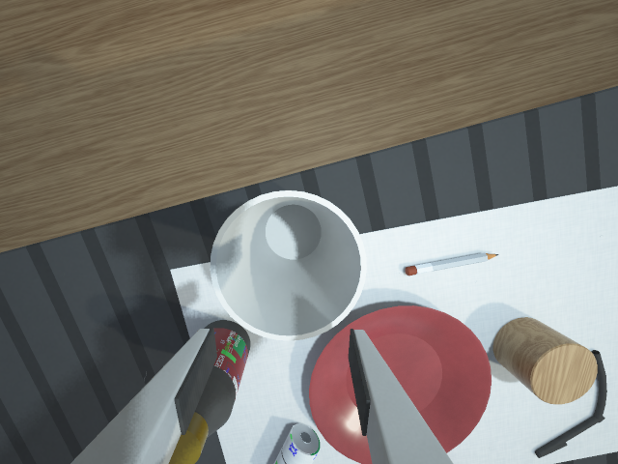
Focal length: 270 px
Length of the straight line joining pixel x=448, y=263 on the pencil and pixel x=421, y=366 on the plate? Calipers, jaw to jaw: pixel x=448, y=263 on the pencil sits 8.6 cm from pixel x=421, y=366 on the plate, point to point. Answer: 8.6 cm.
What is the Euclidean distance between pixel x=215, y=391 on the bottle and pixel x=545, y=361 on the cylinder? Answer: 20.7 cm.
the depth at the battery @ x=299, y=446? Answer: 20.1 cm.
